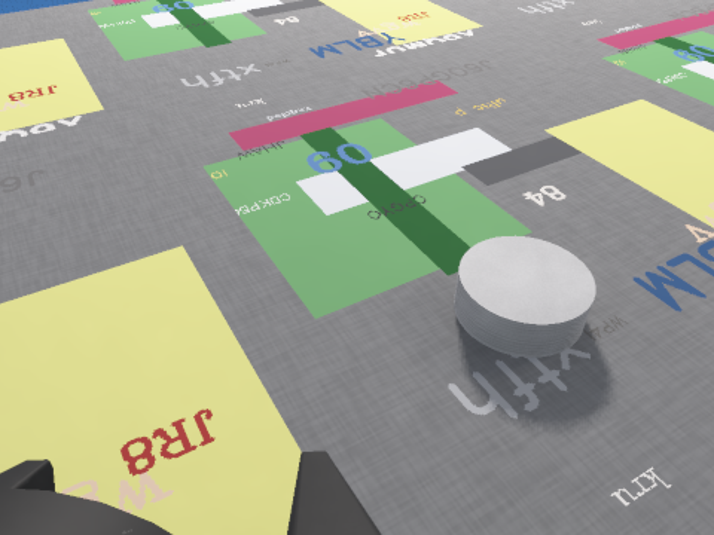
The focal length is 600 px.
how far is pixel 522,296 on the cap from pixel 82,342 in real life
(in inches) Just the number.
7.4
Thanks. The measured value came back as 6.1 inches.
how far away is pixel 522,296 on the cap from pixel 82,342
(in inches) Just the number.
6.1
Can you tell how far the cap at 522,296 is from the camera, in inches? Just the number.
8.1
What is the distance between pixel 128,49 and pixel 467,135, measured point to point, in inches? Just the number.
10.1
